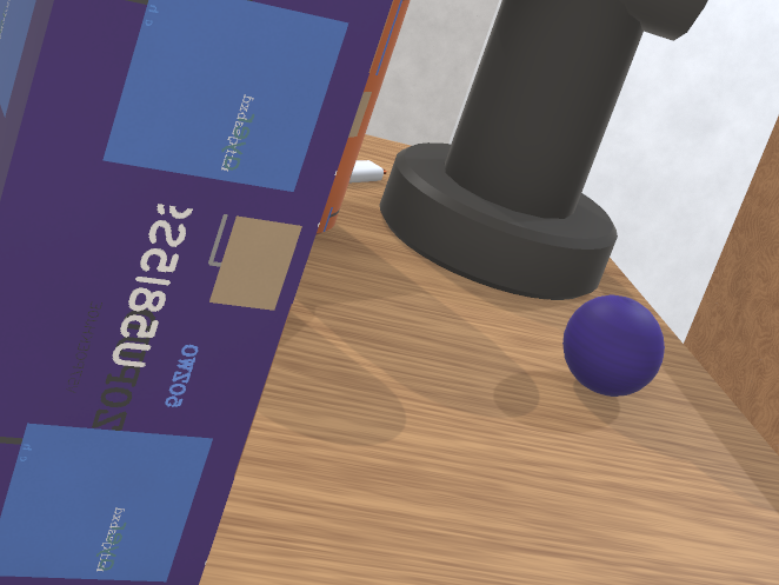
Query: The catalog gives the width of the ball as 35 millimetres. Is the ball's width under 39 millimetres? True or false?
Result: True.
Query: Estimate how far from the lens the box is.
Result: 252 millimetres.
